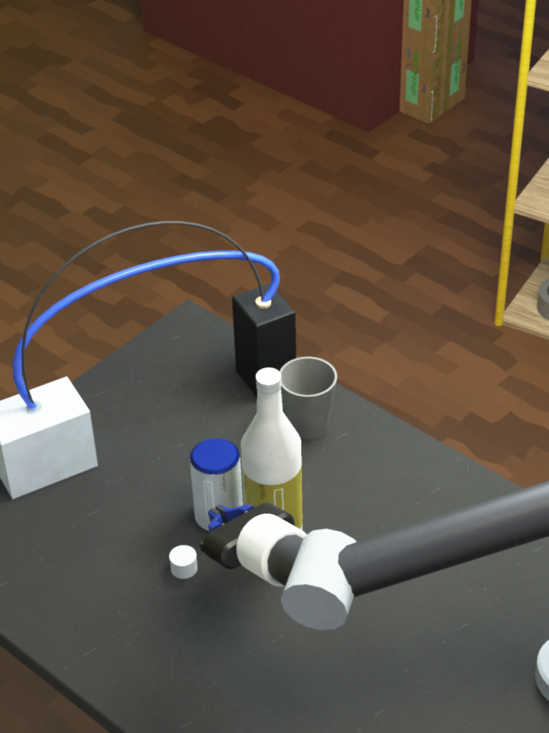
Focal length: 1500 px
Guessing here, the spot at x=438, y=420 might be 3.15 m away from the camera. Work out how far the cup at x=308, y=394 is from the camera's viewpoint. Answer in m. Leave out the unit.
2.18

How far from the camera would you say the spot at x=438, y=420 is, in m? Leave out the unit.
3.2

